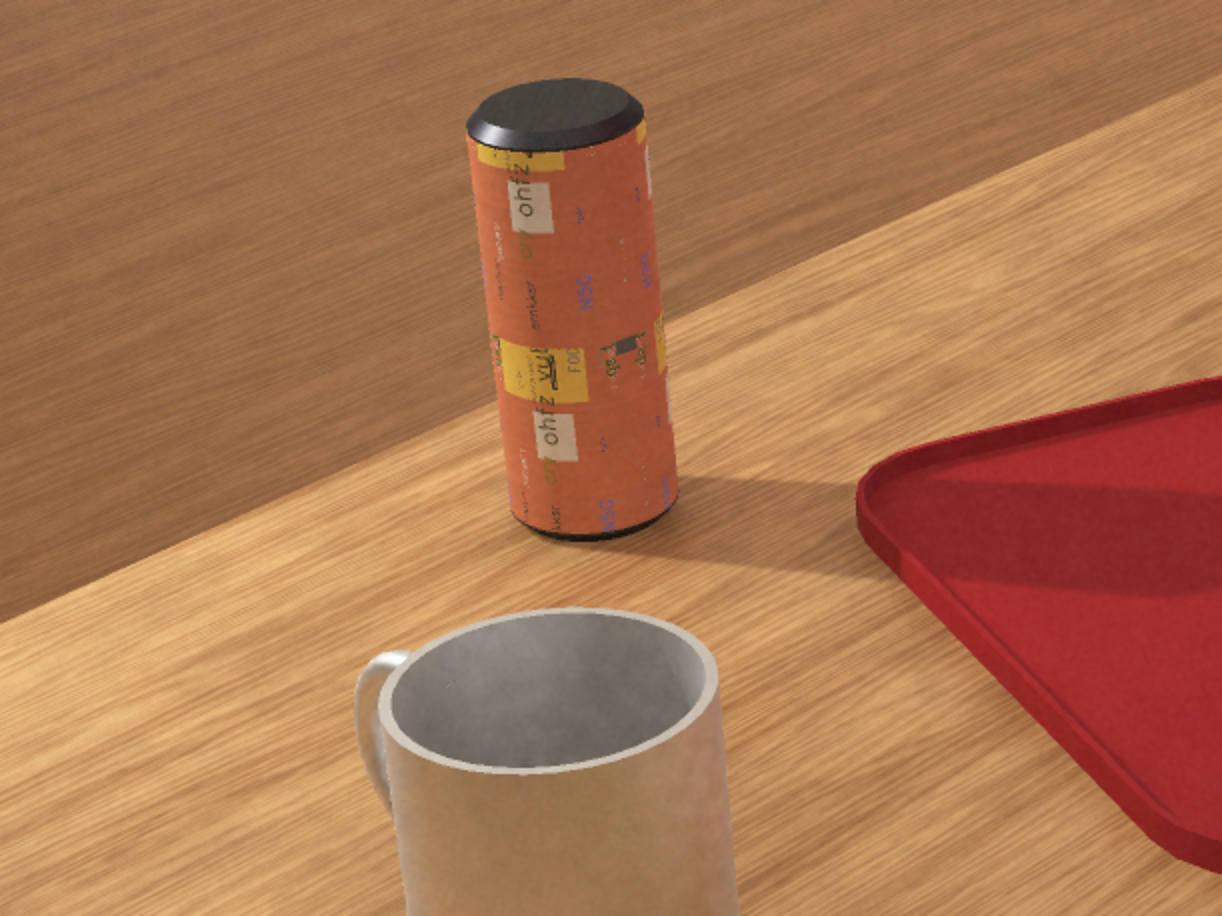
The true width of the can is 5 centimeters.
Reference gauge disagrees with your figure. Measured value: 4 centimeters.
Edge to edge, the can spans 4 centimeters.
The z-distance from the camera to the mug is 65 centimeters.
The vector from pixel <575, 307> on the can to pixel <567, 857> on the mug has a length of 21 centimeters.
